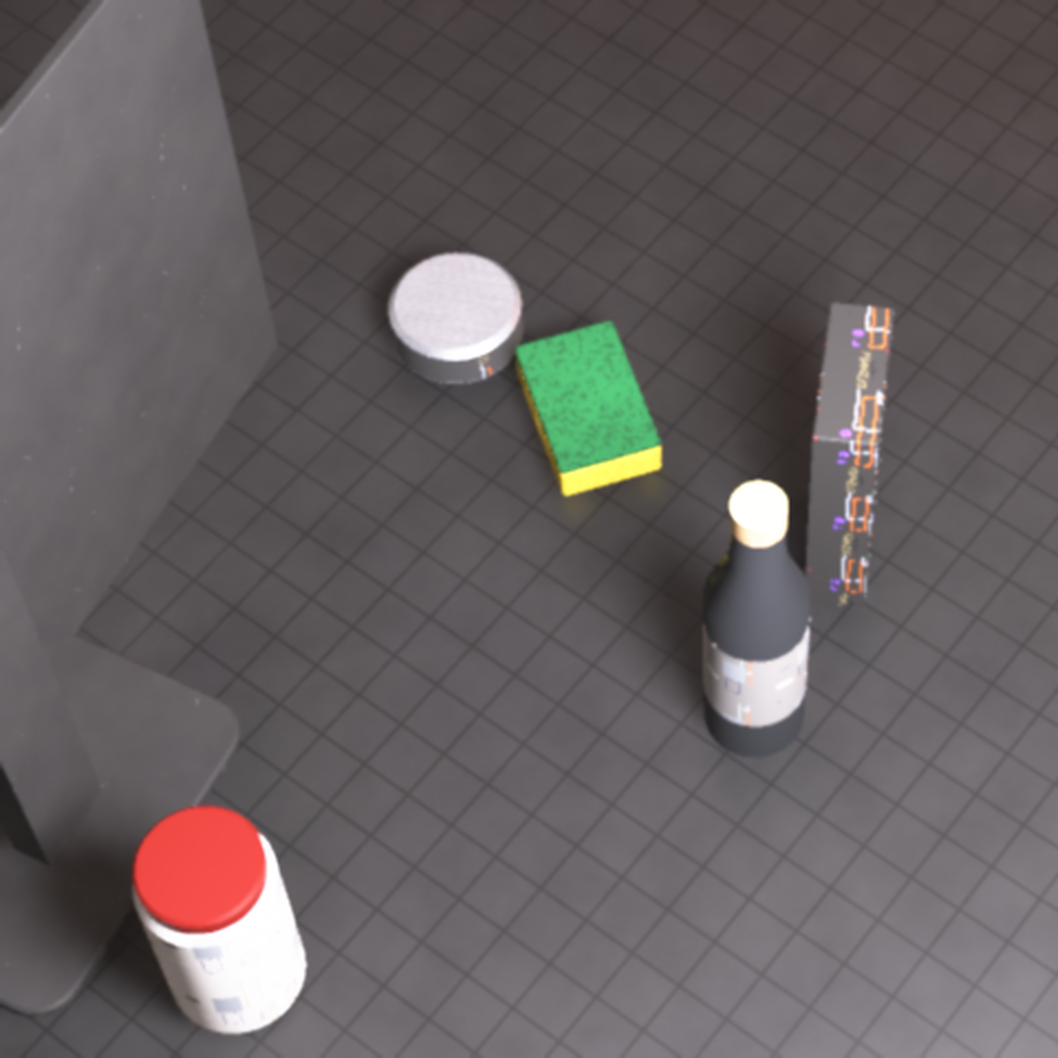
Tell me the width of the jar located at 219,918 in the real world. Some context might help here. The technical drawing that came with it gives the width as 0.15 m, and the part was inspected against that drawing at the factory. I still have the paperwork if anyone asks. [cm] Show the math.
True size = 15.0 cm (from the question)
There's nothing to calculate: the width is 15.0 cm.
